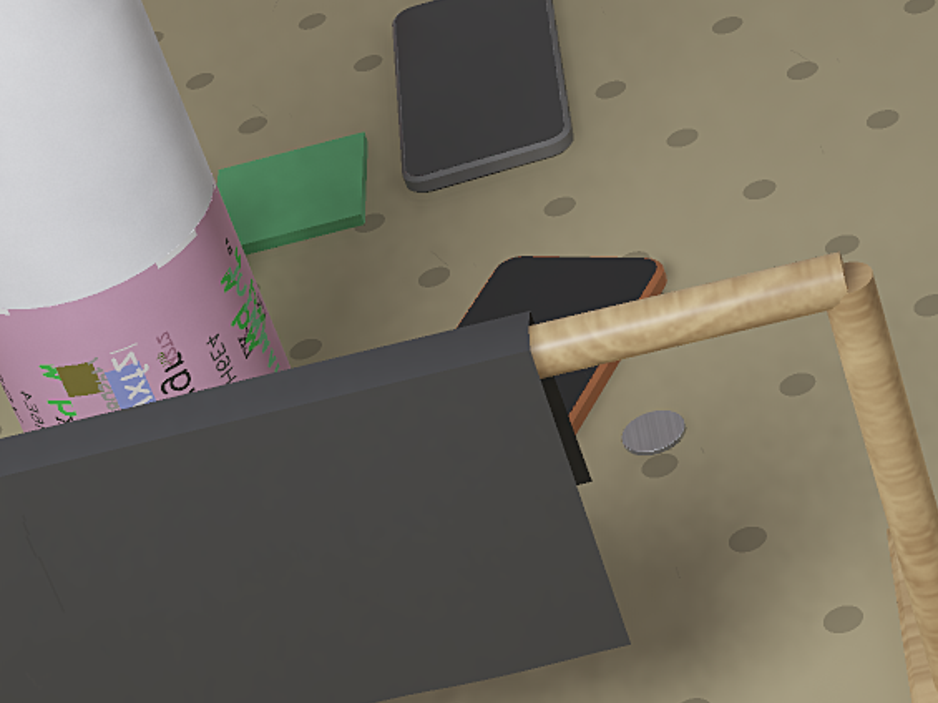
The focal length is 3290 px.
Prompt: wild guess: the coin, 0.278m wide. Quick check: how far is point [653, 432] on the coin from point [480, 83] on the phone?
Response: It comes to 0.262m.

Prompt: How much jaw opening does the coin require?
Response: That'd be about 0.022m.

